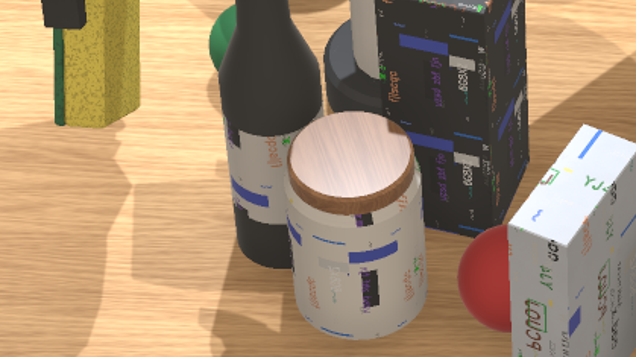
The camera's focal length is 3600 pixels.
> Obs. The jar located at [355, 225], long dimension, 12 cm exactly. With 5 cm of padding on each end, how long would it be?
Going by the figure you gave, it's 22 cm.
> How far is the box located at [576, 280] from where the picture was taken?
That's 174 cm.
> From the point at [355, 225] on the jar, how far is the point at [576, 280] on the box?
13 cm
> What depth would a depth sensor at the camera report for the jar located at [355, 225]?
180 cm.
